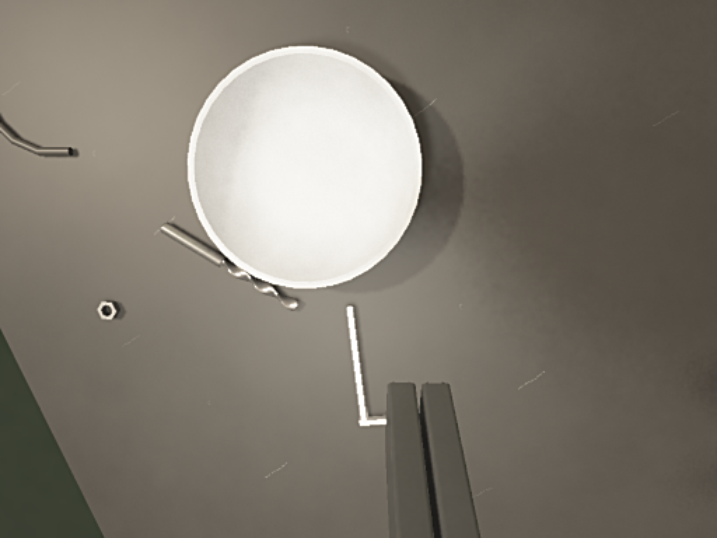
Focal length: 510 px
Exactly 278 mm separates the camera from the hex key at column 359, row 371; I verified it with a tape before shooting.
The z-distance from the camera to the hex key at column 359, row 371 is 278 mm.
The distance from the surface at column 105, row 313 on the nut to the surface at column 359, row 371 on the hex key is 147 mm.
